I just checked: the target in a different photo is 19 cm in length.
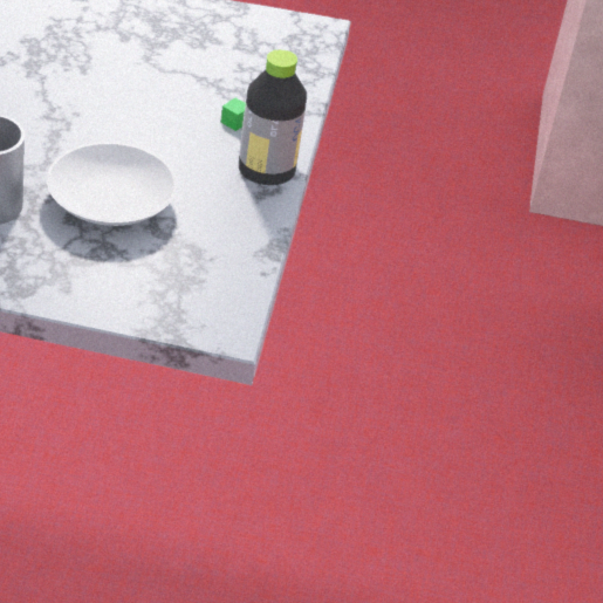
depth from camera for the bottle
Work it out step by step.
Physical size ≈ 14.2 cm
Opposite edges: (264, 184), (283, 50)
Apparent size = √((283 - 264)² + (184 - 50)²) = 135 px
Focal length ≈ 1750 px
Depth = focal length · physical size / apparent size = 1750 · 14.2 / 135 = 184.1 cm
